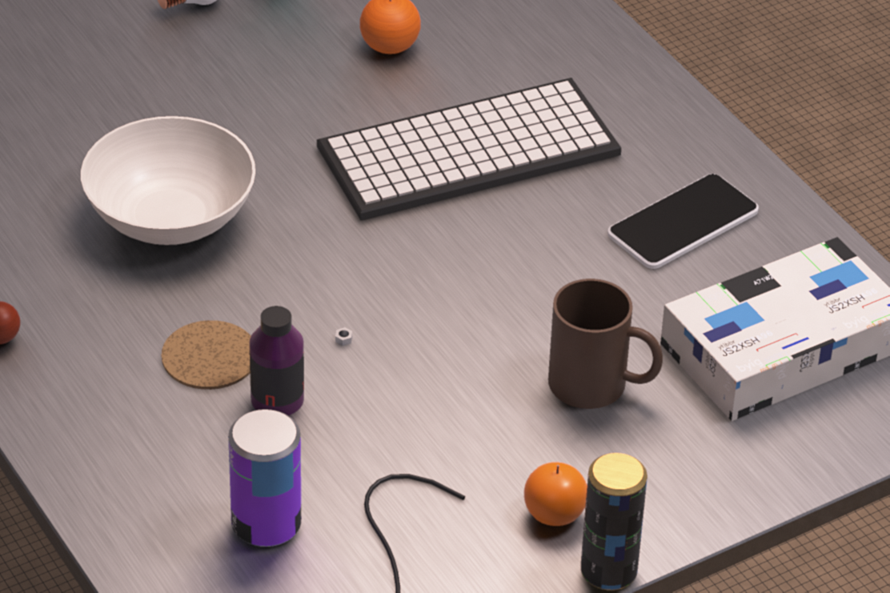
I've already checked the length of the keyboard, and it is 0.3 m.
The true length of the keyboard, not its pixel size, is 0.3 m.
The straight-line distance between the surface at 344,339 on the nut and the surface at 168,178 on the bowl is 0.31 m.
